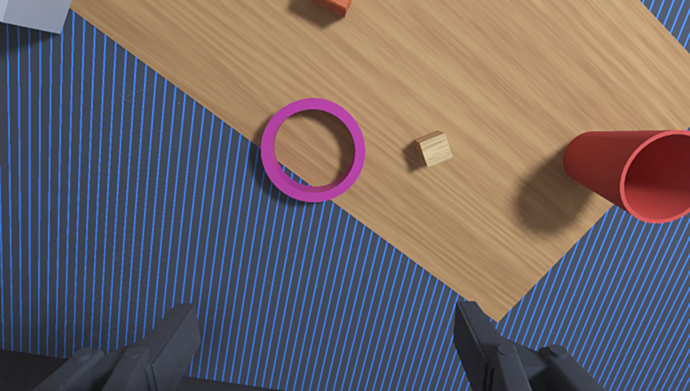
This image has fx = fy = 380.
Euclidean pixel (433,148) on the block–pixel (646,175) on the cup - 7.5 inches
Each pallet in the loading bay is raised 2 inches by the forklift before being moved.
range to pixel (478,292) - 16.5 inches
